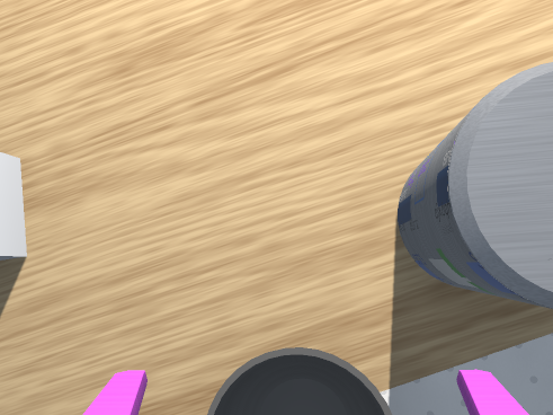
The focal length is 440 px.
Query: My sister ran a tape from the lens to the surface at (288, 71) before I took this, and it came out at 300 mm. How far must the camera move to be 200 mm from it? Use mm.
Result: 100 mm.
